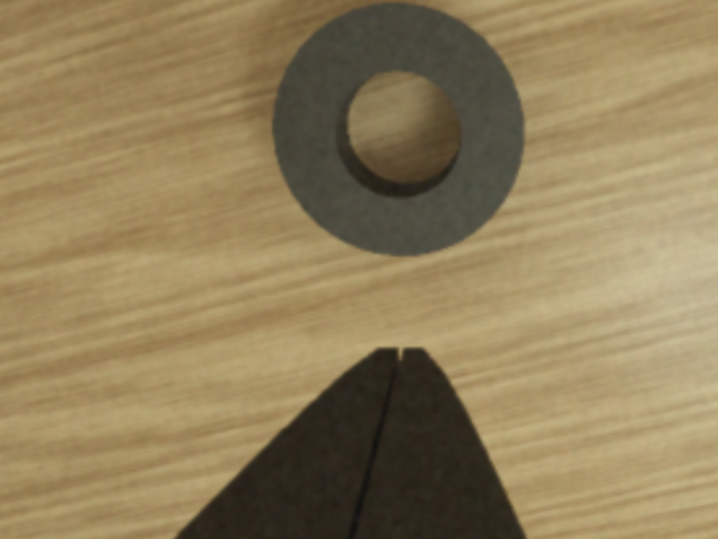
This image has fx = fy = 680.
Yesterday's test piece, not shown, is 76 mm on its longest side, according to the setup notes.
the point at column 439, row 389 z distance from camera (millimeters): 94
